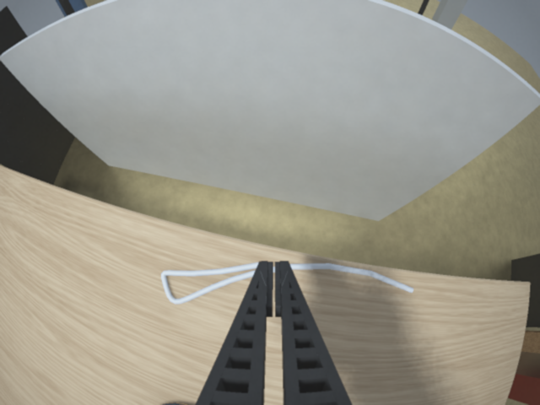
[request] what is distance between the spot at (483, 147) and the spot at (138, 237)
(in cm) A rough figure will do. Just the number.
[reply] 64
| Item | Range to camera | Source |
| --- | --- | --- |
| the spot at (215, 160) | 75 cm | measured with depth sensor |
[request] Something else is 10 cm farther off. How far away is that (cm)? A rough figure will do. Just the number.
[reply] 85
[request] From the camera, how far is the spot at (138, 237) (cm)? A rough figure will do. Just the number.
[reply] 21
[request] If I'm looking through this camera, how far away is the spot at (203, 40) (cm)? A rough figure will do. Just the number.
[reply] 31
